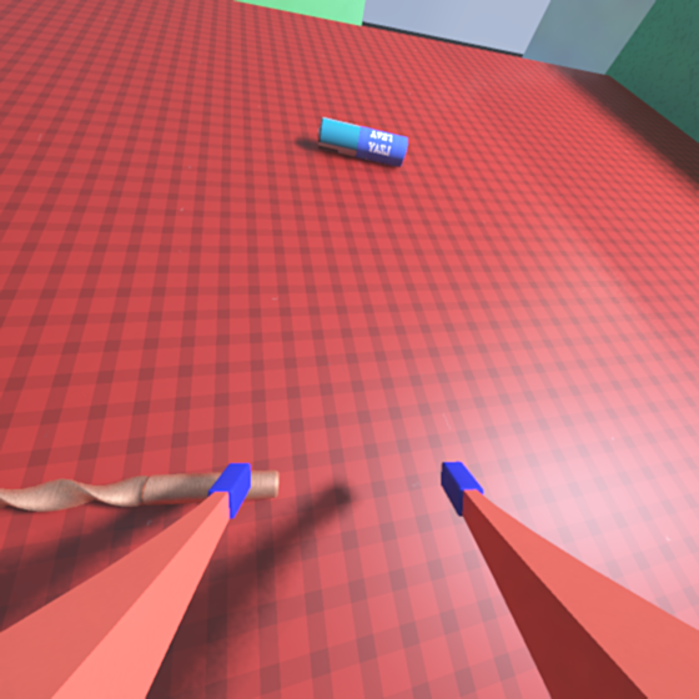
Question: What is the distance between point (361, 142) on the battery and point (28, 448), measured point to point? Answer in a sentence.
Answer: The segment joining point (361, 142) on the battery and point (28, 448) has a length of 269 mm.

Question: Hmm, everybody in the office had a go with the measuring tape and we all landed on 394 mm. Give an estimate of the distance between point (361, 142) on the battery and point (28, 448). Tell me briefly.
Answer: Straight-line distance, point (361, 142) on the battery to point (28, 448): 394 mm.

